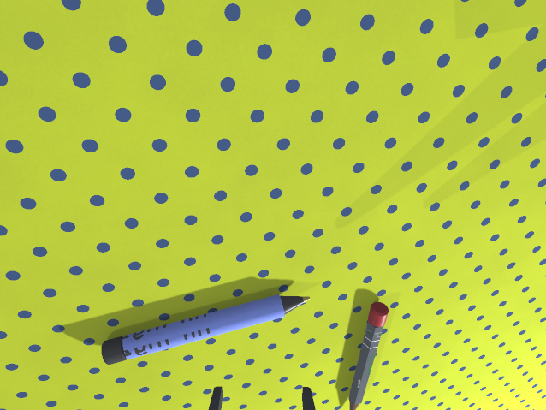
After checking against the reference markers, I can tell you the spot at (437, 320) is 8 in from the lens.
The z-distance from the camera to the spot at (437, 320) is 8 in.
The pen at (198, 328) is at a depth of 6.1 in.
